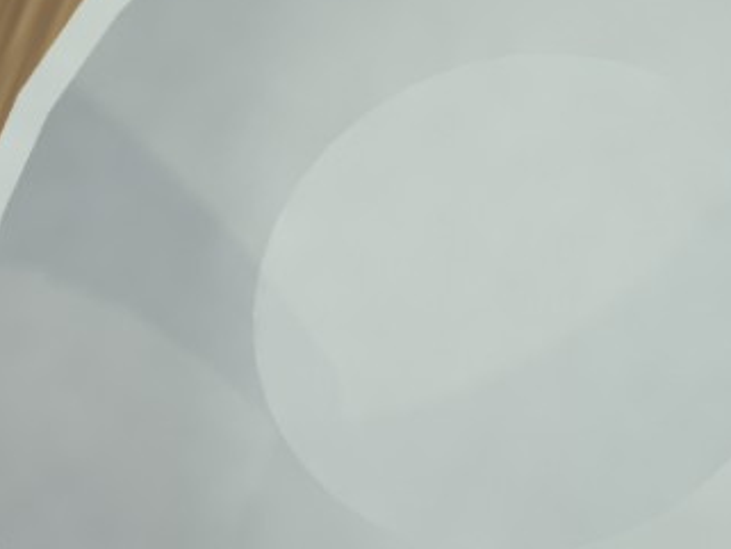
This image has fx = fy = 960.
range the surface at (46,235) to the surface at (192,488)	4.3cm.
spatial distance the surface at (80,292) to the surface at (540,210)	5.7cm.
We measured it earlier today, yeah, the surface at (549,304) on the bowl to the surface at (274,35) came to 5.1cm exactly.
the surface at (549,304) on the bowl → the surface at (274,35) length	5.1cm.
